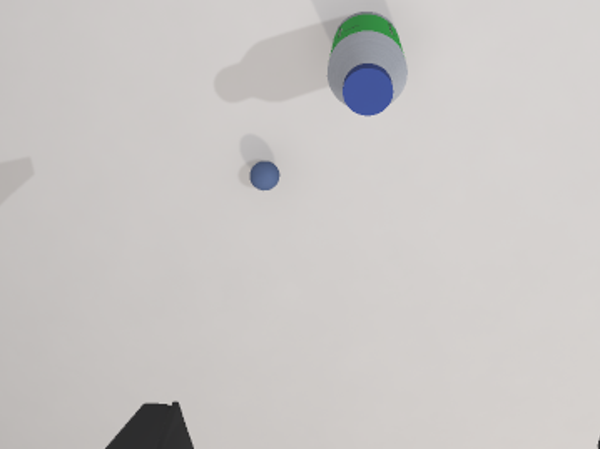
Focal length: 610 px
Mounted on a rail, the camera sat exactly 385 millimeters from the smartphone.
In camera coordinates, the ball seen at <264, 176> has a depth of 529 millimeters.
